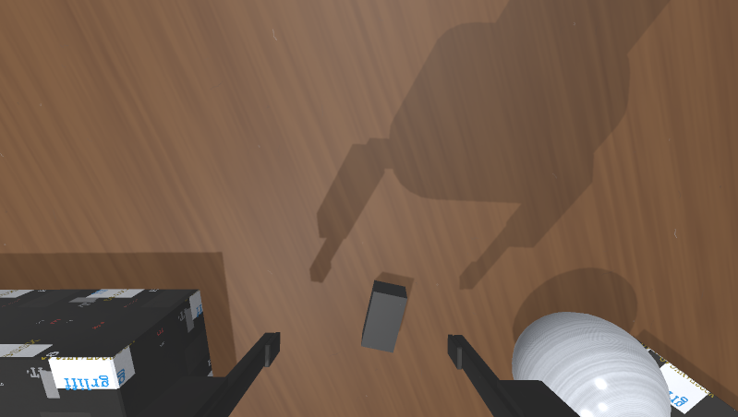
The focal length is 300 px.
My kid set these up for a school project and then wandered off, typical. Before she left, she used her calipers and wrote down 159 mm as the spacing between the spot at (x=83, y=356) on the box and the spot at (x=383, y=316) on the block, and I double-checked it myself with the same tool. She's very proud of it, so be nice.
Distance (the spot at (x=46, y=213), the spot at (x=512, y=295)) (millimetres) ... 332
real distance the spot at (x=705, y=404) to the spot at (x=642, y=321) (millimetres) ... 68
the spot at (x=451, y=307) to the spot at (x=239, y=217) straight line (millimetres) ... 162
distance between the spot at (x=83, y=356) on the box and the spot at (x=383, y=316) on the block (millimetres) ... 159
